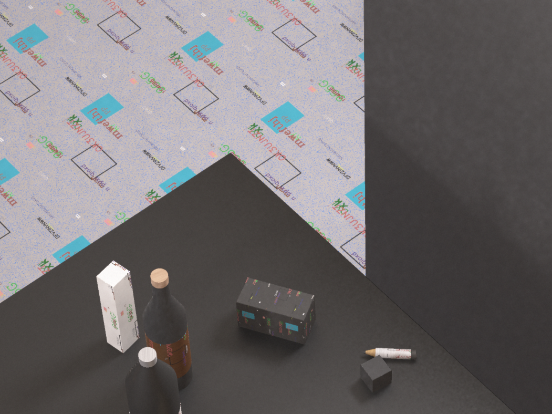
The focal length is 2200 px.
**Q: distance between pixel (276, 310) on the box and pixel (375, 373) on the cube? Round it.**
The distance is about 0.2 meters.

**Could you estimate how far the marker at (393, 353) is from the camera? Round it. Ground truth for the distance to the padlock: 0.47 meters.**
4 meters from the camera.

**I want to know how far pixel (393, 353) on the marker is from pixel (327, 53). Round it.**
approx 1.7 meters

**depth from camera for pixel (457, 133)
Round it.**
4.3 meters or so.

